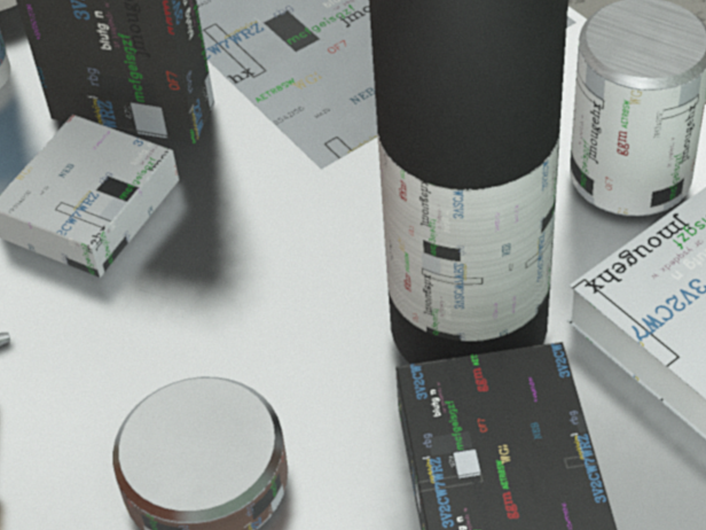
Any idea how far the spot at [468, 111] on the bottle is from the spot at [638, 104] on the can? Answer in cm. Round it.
approximately 19 centimetres

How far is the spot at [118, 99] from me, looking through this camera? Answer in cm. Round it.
approximately 91 centimetres

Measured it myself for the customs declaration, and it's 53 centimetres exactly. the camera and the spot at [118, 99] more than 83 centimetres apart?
no

